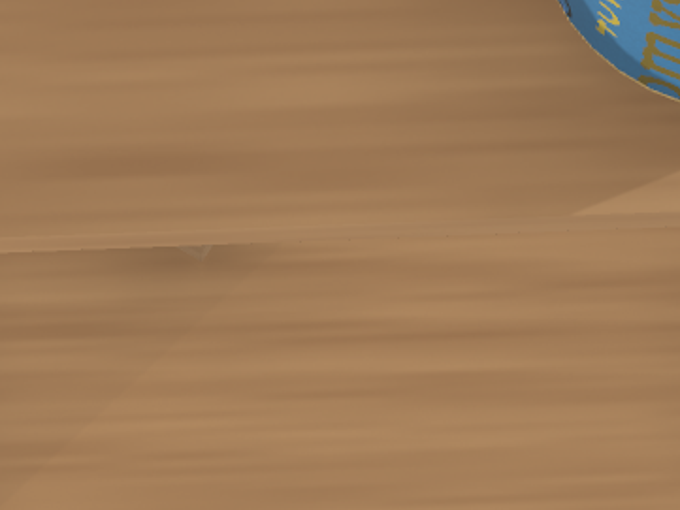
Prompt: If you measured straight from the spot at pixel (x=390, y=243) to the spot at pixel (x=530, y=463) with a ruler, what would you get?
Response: Approx. 0.061 m.

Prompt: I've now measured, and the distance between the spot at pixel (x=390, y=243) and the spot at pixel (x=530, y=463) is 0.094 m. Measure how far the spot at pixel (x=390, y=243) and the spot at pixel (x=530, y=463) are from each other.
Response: 0.094 m.

